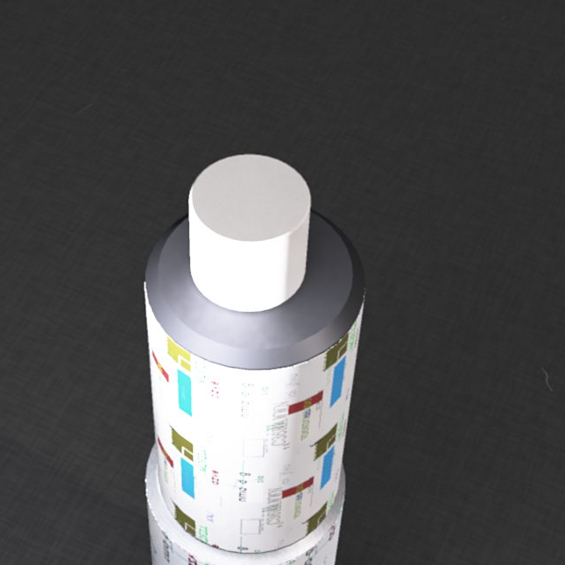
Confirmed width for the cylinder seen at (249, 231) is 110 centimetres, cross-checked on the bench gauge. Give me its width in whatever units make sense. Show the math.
110 centimetres can't be right, so I'll go by the picture.
Distance ≈ 37.4 cm
Edge pixels: (190, 232), (307, 232)
Size in pixels = 307 − 190 = 117 px
Focal length ≈ 1340 px
Real size = distance × size in pixels / focal length = 37.4 × 117 / 1340 = 3.3 cm
